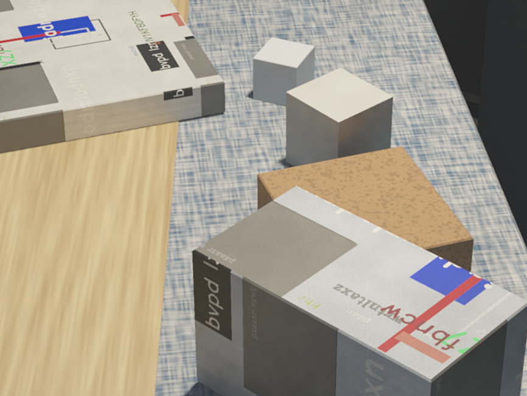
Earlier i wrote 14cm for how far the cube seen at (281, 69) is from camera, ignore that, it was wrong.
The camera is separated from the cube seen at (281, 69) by 91cm.
